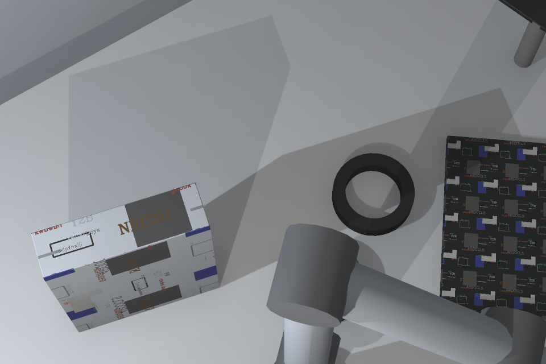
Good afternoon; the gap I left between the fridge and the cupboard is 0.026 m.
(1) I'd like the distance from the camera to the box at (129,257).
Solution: 1.37 m
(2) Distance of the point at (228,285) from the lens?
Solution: 1.61 m
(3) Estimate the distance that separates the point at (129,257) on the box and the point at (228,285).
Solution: 0.27 m
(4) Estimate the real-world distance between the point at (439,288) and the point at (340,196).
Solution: 0.18 m
